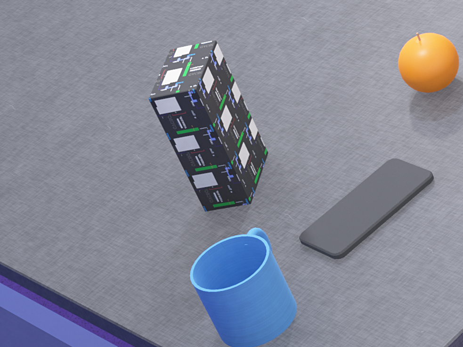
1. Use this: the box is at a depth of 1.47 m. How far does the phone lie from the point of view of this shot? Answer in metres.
1.44 m
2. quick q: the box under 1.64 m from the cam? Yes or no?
yes
